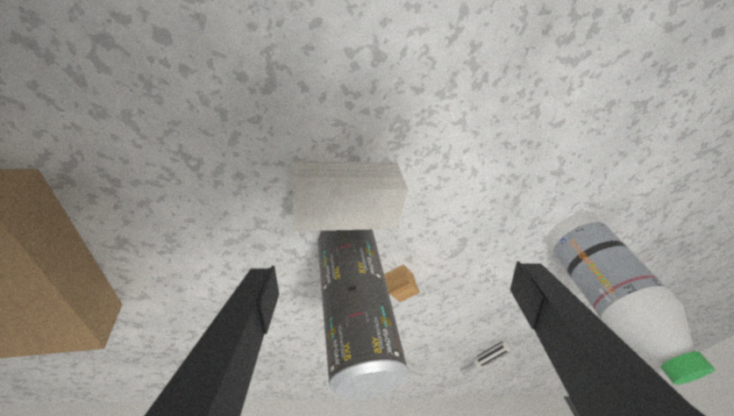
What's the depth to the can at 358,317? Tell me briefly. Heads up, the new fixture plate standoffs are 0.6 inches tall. That's 9 inches.
